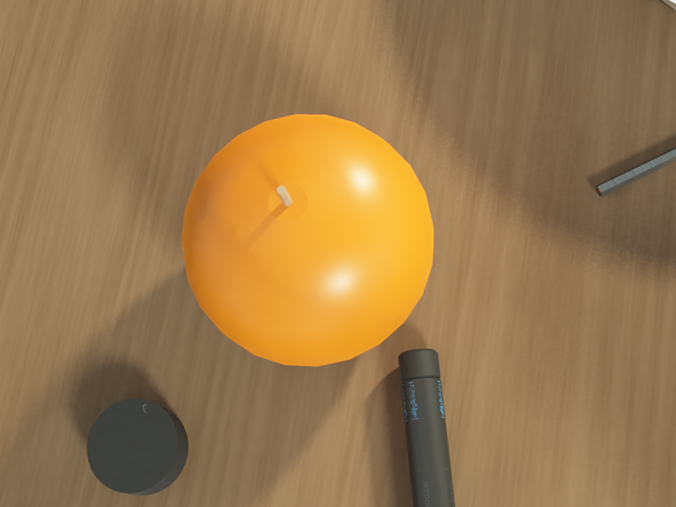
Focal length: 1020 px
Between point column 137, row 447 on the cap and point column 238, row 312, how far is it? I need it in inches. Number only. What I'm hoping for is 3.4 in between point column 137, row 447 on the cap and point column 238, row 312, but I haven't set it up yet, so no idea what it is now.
2.9
